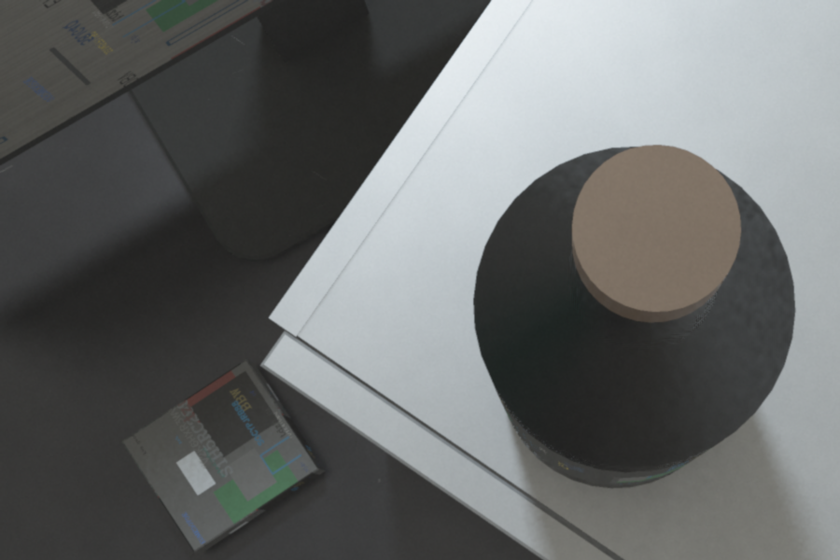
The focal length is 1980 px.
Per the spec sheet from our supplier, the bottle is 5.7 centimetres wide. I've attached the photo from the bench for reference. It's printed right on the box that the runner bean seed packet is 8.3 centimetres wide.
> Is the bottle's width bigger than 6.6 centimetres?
Nope
